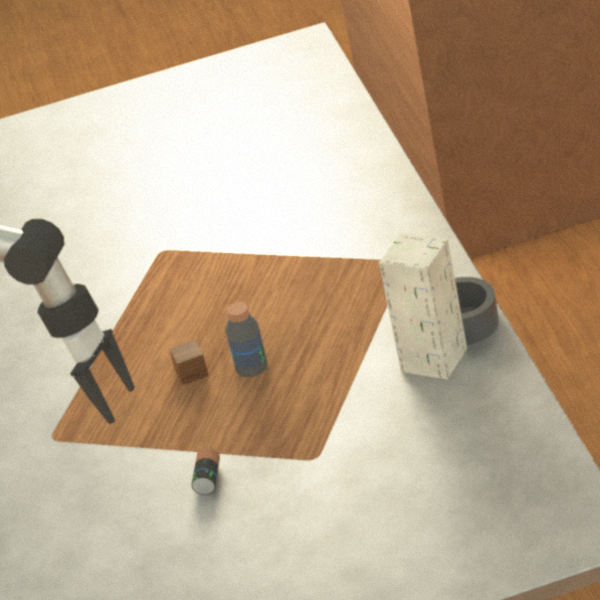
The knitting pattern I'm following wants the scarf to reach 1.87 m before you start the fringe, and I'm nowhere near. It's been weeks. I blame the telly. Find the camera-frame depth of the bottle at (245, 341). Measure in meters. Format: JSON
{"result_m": 3.26}
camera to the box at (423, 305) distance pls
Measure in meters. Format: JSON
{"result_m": 3.14}
